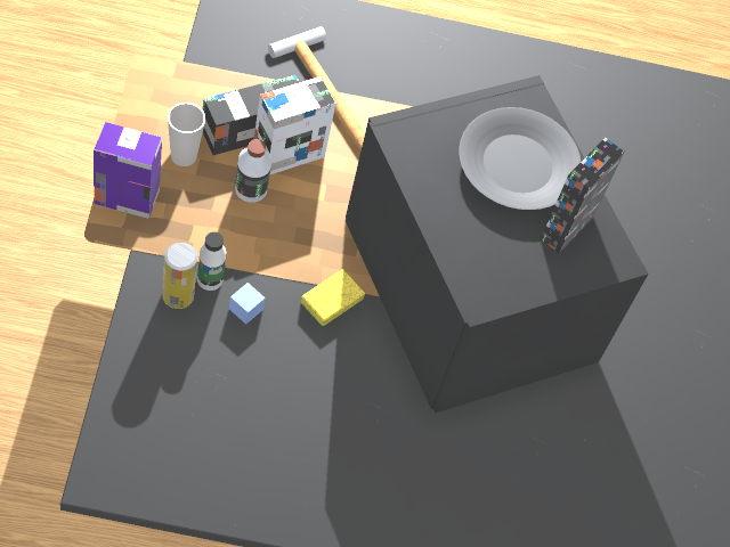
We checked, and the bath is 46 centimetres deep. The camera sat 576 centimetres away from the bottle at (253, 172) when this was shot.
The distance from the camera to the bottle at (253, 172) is 576 centimetres.
